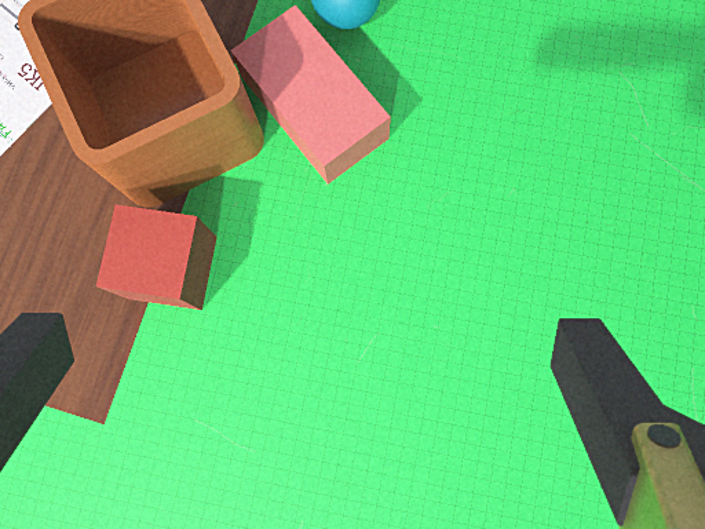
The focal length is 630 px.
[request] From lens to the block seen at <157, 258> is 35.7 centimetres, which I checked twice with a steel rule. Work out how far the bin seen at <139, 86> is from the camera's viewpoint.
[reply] 42.8 centimetres
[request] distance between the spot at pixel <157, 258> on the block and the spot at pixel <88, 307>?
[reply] 7.9 centimetres
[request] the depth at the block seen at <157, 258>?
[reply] 35.7 centimetres
